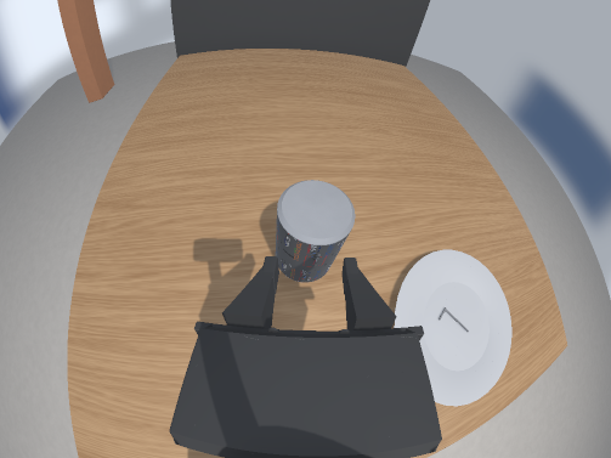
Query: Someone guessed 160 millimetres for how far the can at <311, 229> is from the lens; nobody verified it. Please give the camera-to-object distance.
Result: The can at <311, 229> sits 208 millimetres from the camera.
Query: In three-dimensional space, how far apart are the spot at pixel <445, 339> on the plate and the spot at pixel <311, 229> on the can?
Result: The direct distance between the spot at pixel <445, 339> on the plate and the spot at pixel <311, 229> on the can works out to 247 millimetres.
